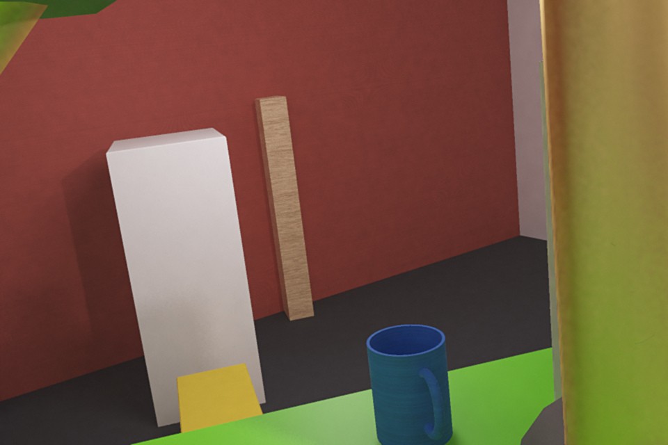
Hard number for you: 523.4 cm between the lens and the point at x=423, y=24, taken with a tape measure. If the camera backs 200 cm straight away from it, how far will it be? 723.4 cm
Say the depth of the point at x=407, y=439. 89.6 cm
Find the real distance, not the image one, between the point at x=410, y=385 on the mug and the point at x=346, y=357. 318.7 cm
